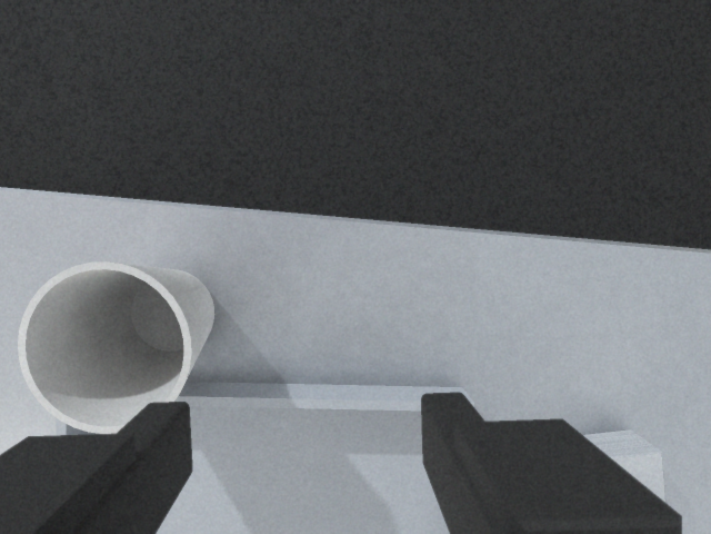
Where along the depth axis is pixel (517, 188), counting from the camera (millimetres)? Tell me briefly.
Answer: The depth is 1243mm.
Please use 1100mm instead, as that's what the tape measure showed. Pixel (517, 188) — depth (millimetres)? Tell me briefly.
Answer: That's 1100mm.
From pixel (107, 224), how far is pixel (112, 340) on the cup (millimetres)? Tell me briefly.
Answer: It comes to 60mm.
